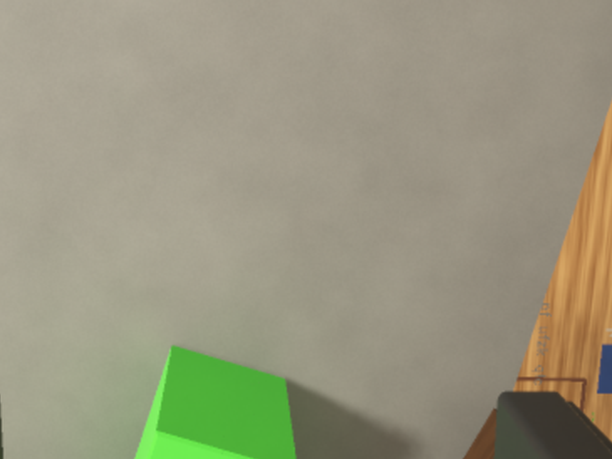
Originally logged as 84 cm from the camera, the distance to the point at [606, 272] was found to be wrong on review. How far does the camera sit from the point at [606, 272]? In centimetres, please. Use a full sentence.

The distance between the lens and the point at [606, 272] is 28 cm.

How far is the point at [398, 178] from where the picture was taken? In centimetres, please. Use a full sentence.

The camera is separated from the point at [398, 178] by 27 cm.

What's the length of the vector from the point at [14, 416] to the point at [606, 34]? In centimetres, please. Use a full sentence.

In the real scene, the point at [14, 416] and the point at [606, 34] are separated by 24 cm, point to point.

